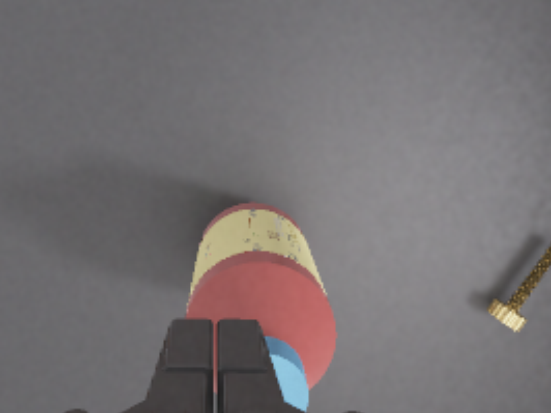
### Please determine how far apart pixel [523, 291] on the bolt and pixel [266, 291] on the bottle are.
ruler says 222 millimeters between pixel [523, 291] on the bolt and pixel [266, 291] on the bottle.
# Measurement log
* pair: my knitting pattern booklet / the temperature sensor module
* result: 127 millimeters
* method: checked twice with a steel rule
Straight line: 222 millimeters.

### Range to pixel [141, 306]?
Depth: 430 millimeters.

